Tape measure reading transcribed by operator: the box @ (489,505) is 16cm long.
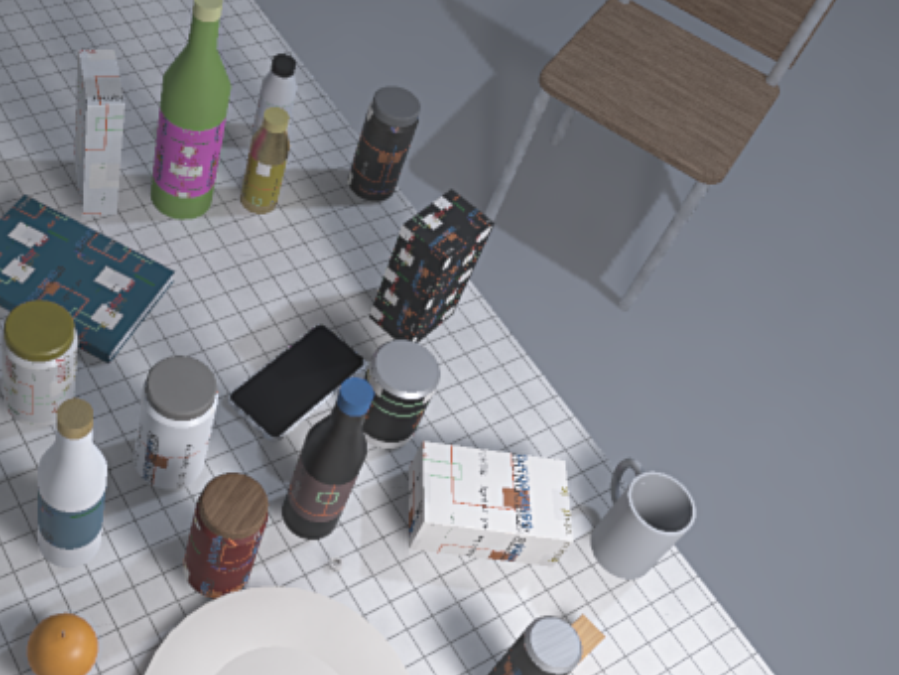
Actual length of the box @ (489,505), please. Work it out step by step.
Physical size ≈ 16.0 cm (your figure)
There's nothing to calculate: the length is 16.0 cm.
